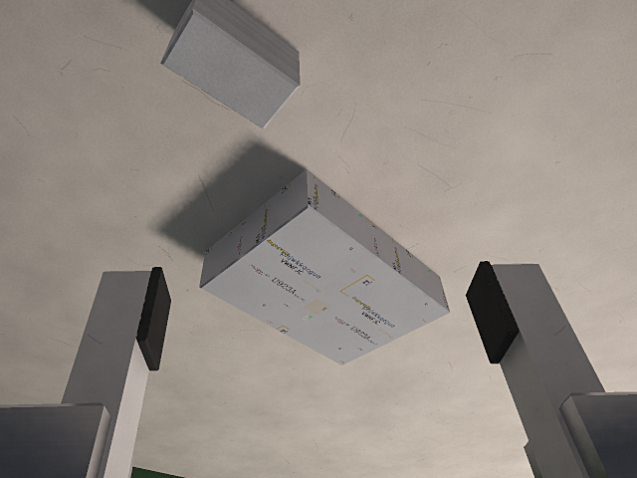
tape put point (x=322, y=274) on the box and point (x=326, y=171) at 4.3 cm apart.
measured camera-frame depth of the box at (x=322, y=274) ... 20.1 cm
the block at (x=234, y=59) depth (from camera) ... 13.2 cm
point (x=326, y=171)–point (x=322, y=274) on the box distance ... 4.3 cm
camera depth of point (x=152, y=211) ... 20.2 cm
